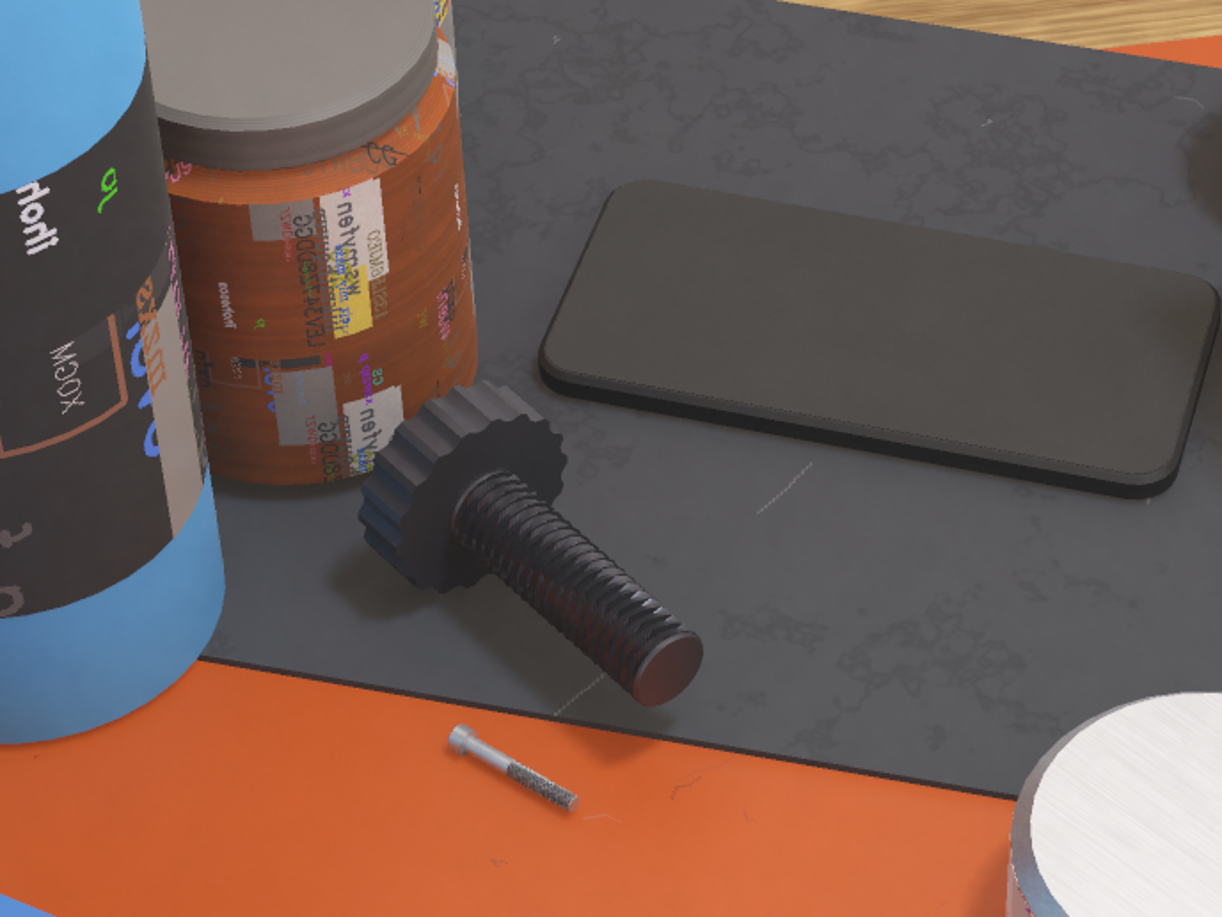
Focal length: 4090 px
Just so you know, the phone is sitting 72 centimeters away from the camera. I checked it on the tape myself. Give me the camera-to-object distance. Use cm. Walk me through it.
Distance ≈ 72.0 cm (from the question)
So the depth is 72.0 cm.
